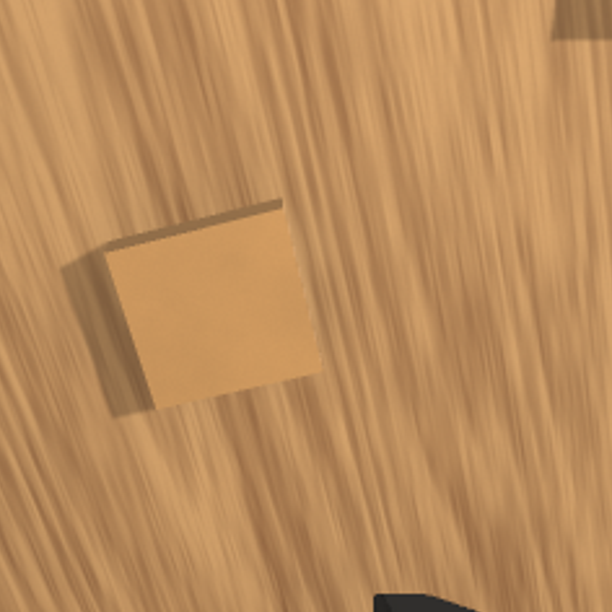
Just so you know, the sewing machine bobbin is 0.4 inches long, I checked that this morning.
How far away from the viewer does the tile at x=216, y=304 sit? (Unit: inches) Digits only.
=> 10.4
